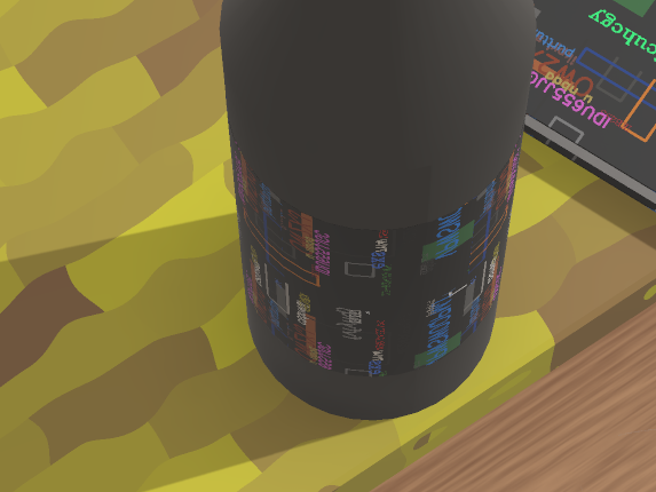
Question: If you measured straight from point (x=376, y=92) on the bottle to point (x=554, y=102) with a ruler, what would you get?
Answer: About 0.221 meters.

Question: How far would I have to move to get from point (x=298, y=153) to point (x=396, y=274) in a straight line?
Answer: About 0.07 meters.

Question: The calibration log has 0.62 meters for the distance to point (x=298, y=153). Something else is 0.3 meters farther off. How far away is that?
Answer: 0.92 meters.

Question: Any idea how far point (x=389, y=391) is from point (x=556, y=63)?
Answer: About 0.123 meters.

